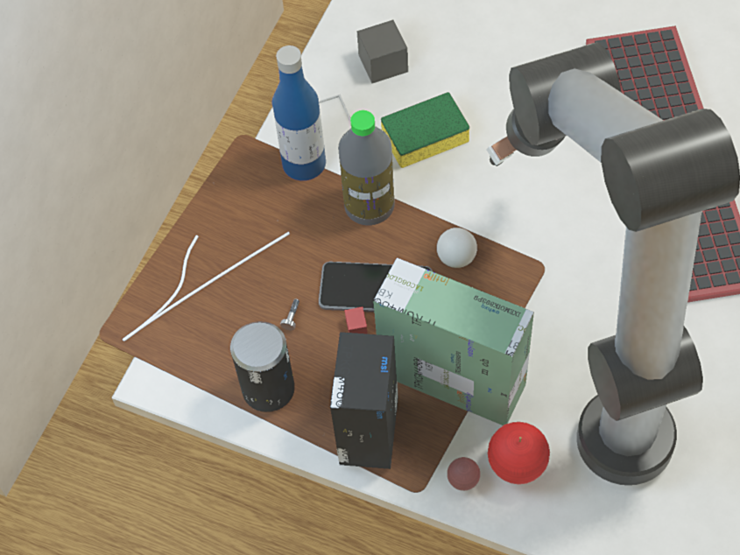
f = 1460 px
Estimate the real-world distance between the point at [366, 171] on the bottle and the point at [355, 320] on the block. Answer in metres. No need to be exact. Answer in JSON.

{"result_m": 0.2}

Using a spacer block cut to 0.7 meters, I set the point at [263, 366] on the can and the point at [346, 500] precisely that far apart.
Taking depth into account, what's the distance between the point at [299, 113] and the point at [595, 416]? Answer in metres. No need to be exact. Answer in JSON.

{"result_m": 0.5}

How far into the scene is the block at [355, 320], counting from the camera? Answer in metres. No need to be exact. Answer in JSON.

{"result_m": 1.7}

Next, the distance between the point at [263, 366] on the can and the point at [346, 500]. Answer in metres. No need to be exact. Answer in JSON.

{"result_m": 0.7}

